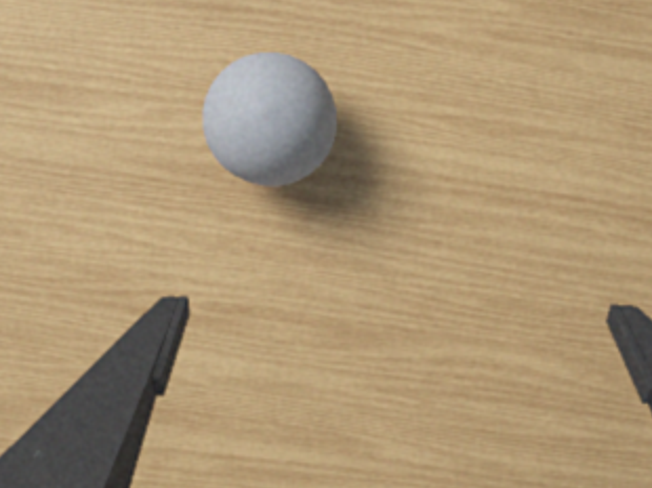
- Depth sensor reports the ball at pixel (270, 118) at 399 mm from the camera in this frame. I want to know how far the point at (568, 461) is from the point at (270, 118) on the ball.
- Roughly 304 mm
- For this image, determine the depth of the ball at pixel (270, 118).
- 399 mm
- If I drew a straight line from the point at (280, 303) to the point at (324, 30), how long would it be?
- Roughly 187 mm
